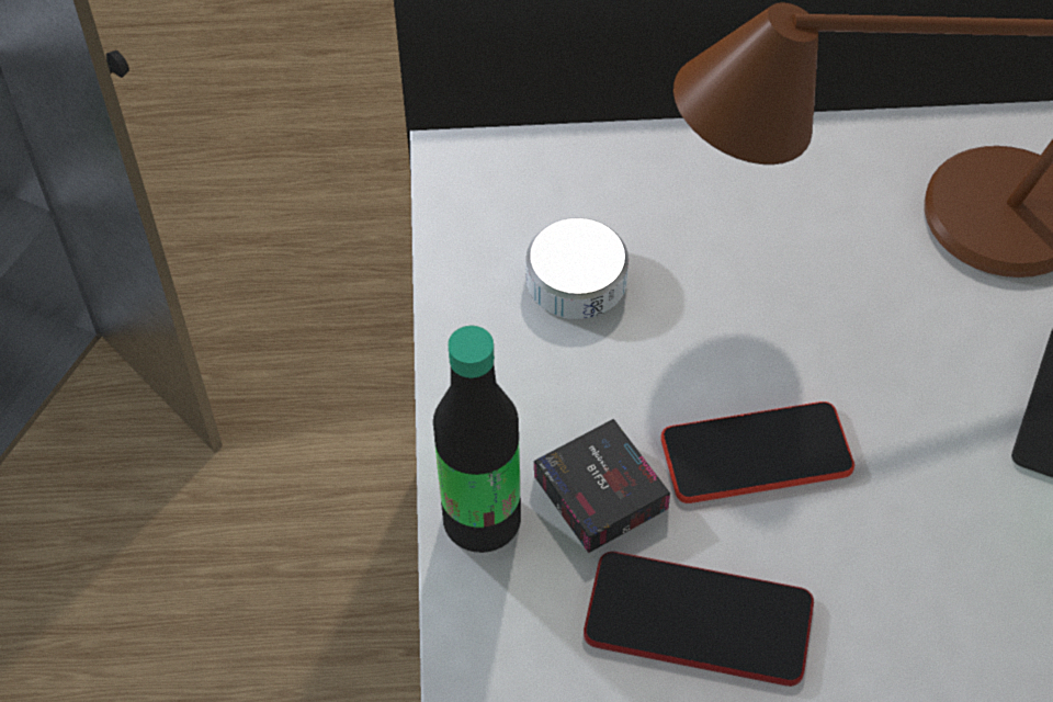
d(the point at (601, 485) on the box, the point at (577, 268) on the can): 0.2 meters
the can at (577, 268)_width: 0.08 meters
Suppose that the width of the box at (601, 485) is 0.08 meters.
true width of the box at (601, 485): 0.08 meters
